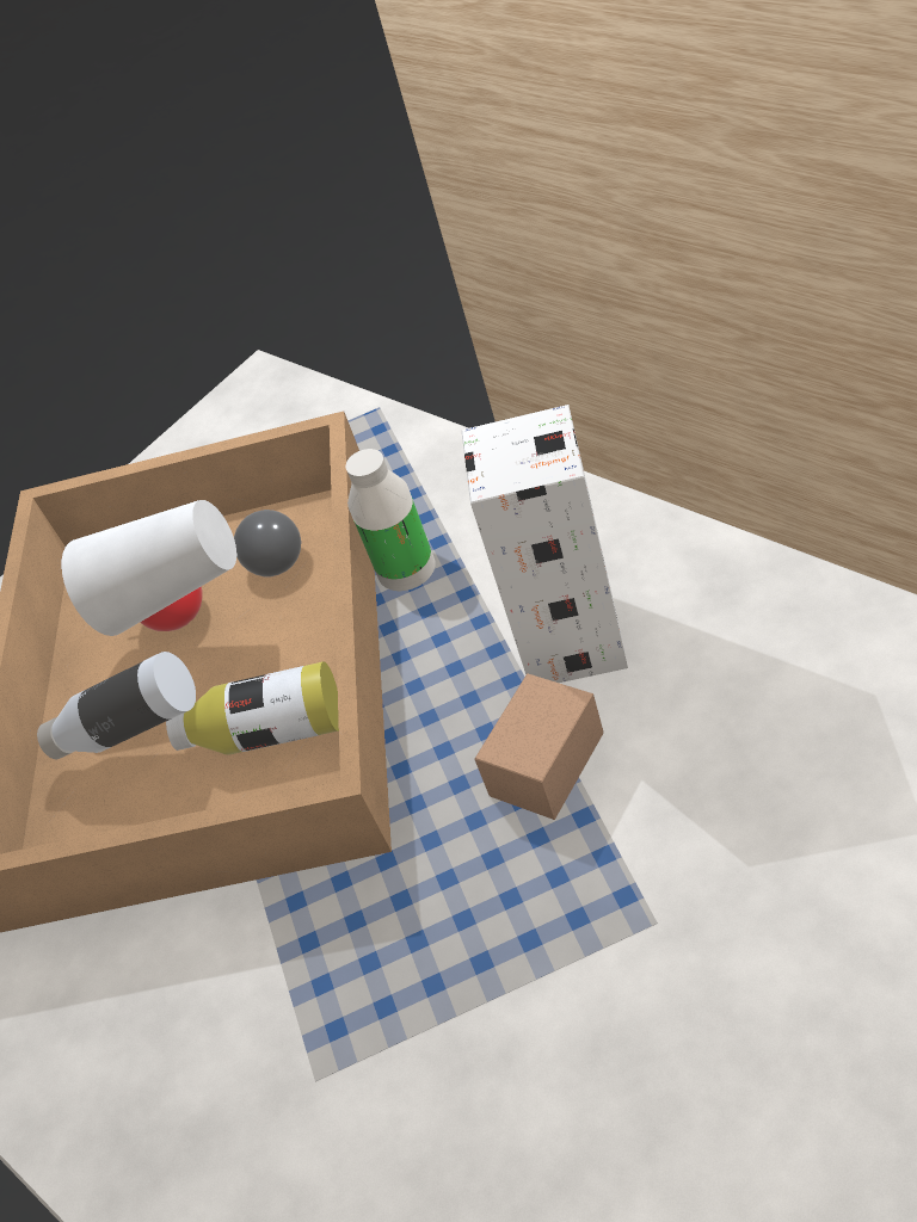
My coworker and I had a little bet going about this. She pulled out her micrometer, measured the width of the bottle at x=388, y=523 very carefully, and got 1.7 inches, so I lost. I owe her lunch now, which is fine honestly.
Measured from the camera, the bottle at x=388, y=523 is 35.9 inches away.
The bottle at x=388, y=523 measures 1.7 inches across.
